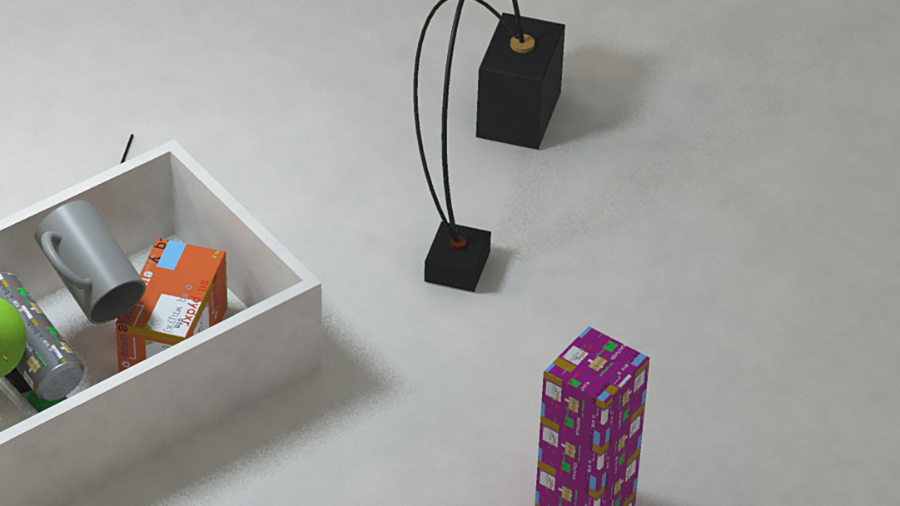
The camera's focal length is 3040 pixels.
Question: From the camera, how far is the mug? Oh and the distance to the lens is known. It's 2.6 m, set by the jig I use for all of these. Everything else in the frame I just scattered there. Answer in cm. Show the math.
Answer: Distance from the camera = 260.0 cm, as given
No estimate is needed, so the answer is 260.0 cm.
